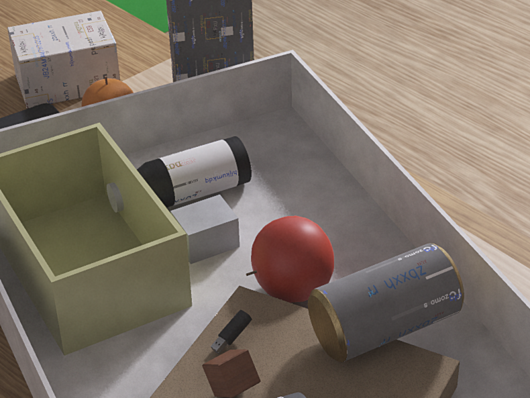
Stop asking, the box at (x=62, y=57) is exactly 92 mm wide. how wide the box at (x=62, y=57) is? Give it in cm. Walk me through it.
Actual span: about 9.2 cm (given)
No estimate is needed, so the answer is 9.2 cm.
